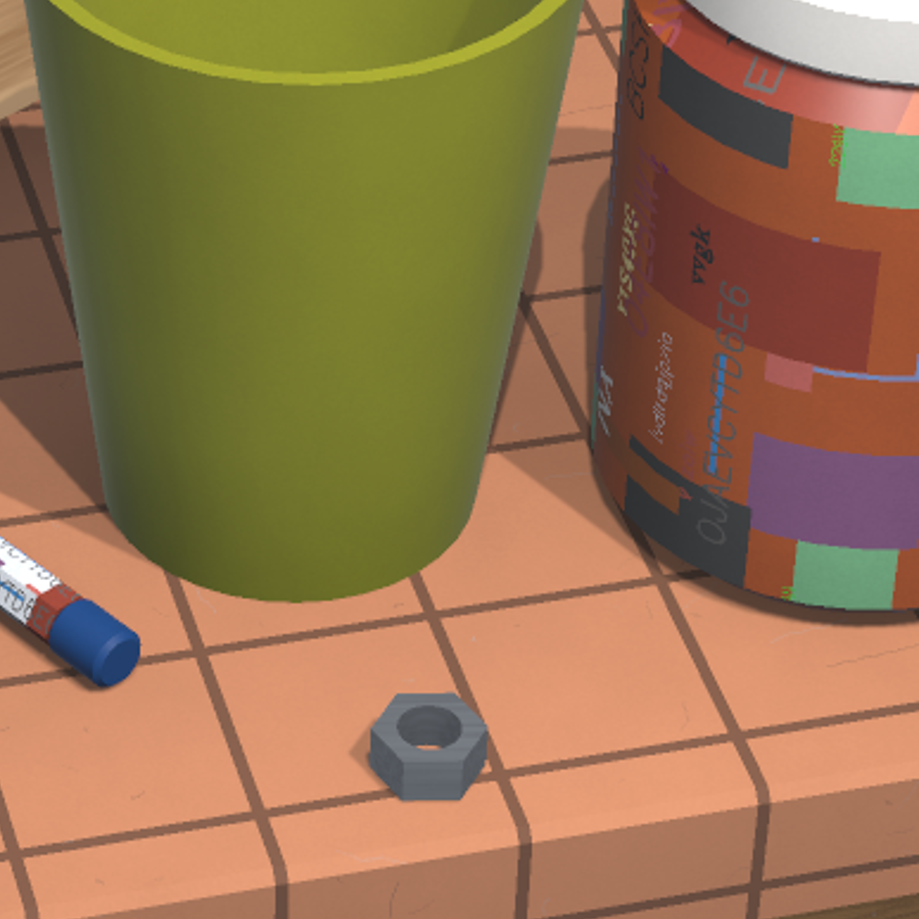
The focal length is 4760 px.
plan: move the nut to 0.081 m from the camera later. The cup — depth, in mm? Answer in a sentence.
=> Relative to the camera, the cup sits at a depth of 721 millimeters.
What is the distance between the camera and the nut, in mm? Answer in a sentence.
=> The depth of the nut is 755 millimeters.
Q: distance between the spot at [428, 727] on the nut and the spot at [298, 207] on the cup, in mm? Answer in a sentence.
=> Measured in 3D, the distance from the spot at [428, 727] on the nut to the spot at [298, 207] on the cup is 91 millimeters.
